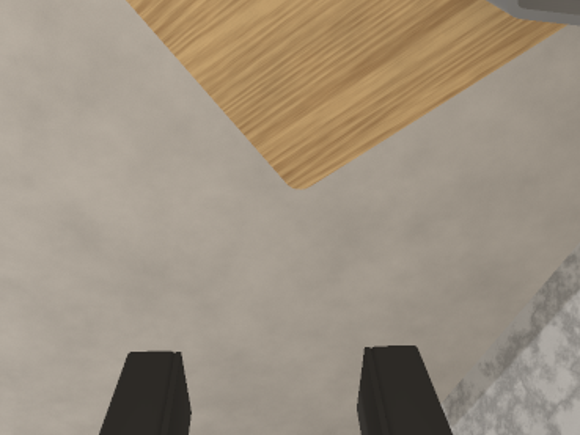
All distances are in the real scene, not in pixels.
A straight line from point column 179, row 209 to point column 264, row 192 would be 65 mm long.
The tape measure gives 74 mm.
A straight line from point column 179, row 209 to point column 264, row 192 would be 74 mm long.
